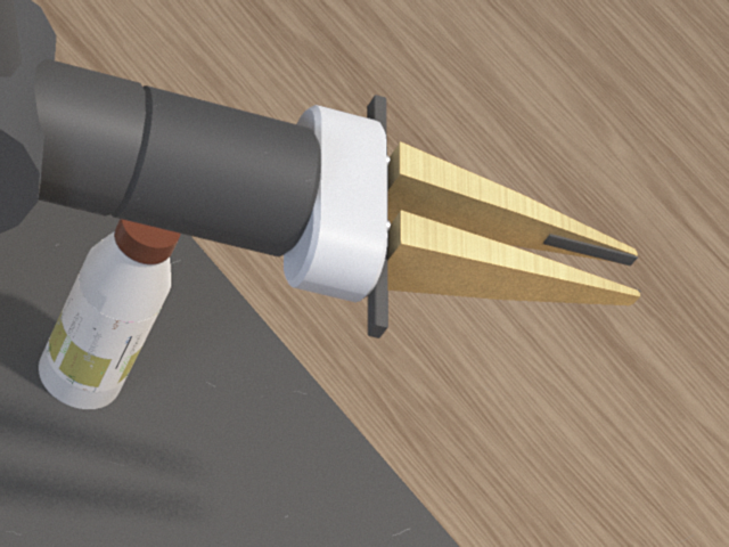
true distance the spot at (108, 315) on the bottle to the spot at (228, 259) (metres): 1.141
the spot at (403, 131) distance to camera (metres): 2.683
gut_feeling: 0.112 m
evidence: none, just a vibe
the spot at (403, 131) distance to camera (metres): 2.683
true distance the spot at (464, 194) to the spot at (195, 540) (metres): 0.292
